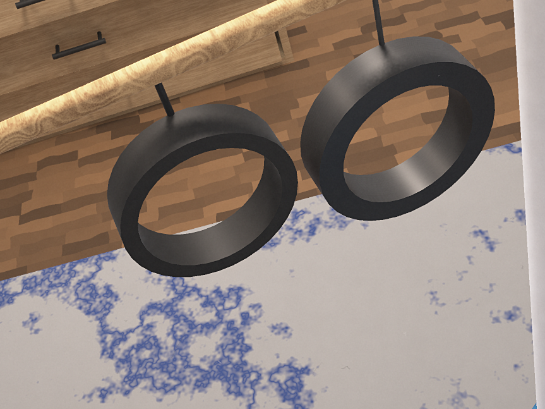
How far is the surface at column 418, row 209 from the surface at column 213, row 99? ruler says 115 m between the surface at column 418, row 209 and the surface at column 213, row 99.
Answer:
About 115cm, going by the photo. Is 115 m a typo?
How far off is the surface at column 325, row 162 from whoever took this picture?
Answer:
42.7cm.
